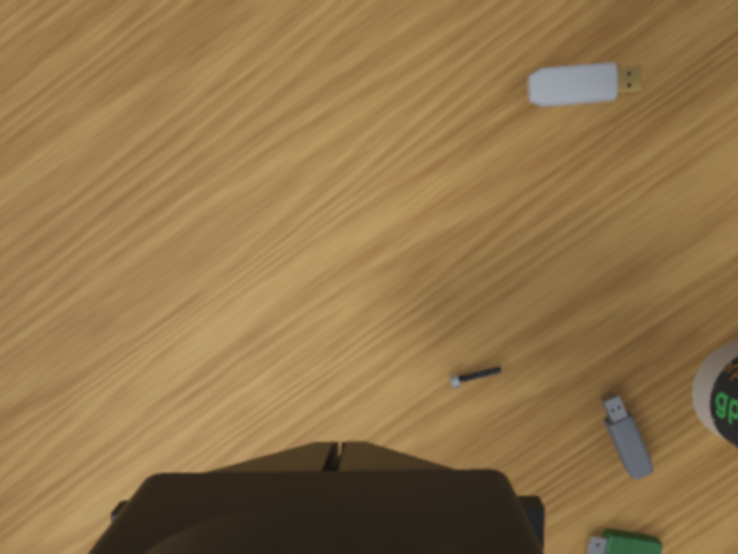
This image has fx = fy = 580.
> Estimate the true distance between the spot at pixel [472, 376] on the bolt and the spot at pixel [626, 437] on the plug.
8.3 cm
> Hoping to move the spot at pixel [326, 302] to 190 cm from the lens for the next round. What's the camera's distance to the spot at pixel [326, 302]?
28.7 cm
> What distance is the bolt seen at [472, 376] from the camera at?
28.8 cm
